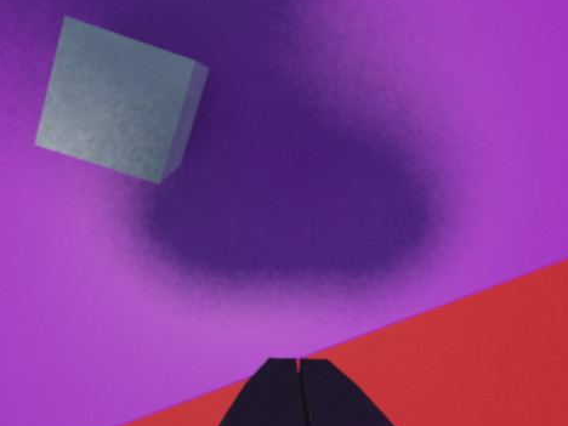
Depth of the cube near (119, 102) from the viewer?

11.6 centimeters

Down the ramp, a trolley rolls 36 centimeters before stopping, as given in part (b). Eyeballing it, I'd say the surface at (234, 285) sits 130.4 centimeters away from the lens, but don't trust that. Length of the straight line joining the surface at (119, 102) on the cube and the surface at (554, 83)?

14.3 centimeters

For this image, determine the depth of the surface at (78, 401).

17.7 centimeters

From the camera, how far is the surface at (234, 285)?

16.9 centimeters

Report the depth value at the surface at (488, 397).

129.9 centimeters

